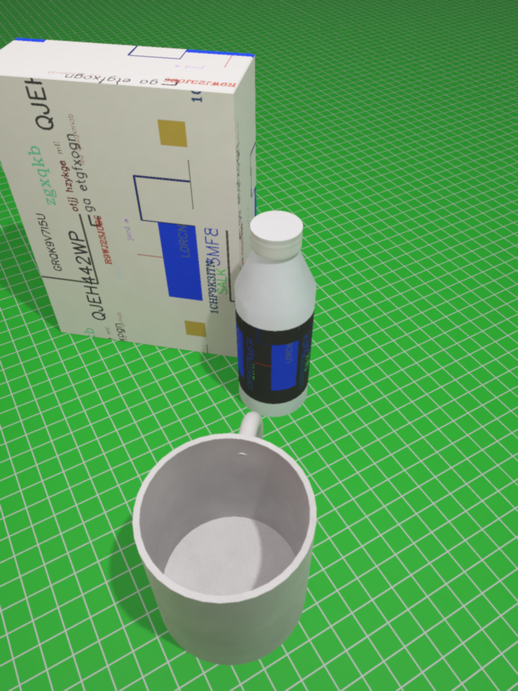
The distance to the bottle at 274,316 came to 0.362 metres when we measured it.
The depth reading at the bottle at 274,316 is 0.362 metres.
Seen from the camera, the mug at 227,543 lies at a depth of 0.363 metres.
